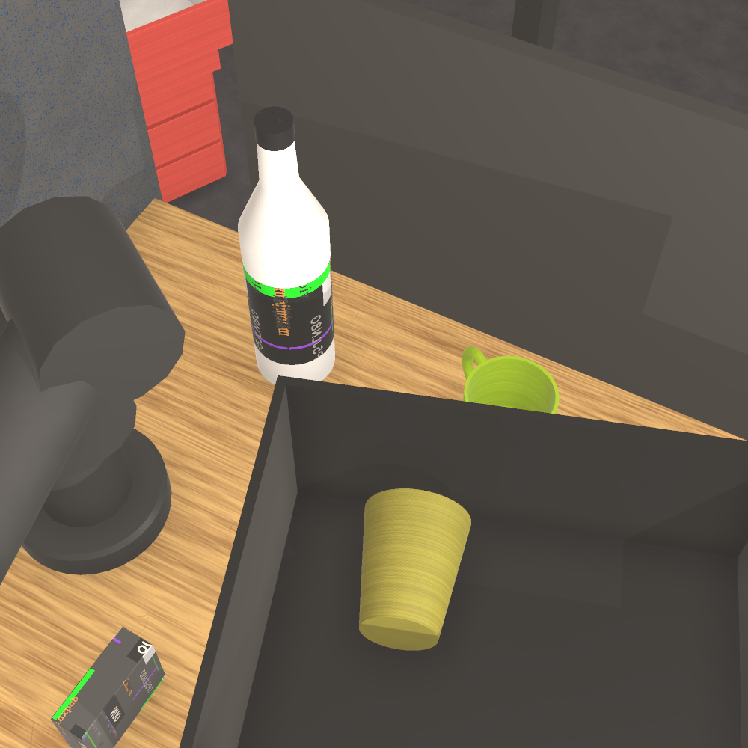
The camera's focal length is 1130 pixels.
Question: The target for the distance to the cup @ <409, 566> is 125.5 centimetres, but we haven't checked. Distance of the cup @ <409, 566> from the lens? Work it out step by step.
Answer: Real size ~ 12.6 cm
Edge pixels: (381, 645), (424, 491)
Size in pixels = sqrt((424 - 381)**2 + (645 - 491)**2) = 160 px
Distance from the camera = focal length * real size / size in pixels = 1130 * 12.6 / 160 = 89.0 cm
